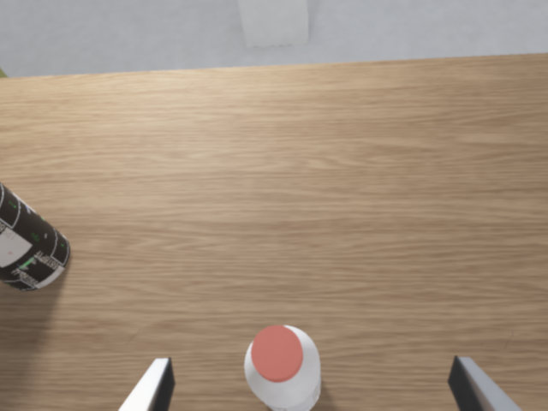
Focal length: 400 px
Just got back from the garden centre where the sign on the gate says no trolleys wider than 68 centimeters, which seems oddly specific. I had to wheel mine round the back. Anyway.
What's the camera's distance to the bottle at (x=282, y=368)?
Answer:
~22.7 centimeters
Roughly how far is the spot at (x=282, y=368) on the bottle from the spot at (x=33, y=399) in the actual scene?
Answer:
~25.6 centimeters
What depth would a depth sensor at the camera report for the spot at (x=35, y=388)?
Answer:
~35.7 centimeters
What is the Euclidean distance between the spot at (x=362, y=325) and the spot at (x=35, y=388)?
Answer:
~29 centimeters
